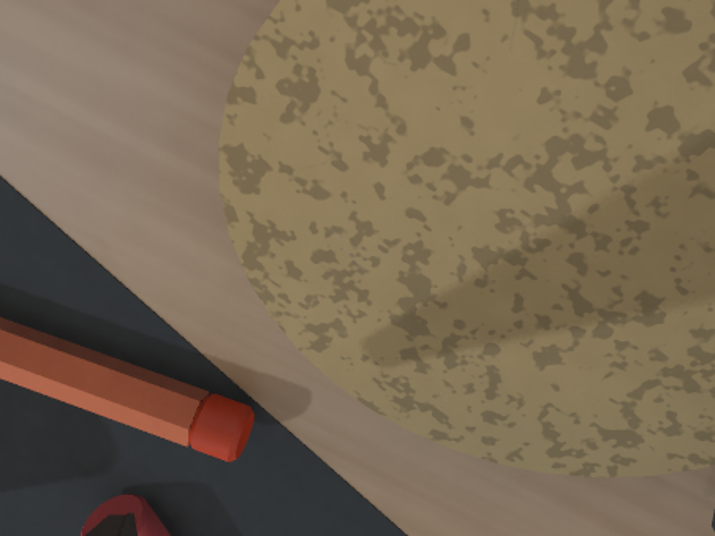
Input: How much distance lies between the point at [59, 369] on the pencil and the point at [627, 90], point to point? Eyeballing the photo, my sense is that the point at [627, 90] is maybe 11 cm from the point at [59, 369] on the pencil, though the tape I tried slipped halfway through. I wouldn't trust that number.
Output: 11.2 cm
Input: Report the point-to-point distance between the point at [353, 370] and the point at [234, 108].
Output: 4.9 cm
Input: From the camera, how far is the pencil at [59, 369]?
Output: 16.1 cm
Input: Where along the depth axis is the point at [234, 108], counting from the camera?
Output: 11.7 cm
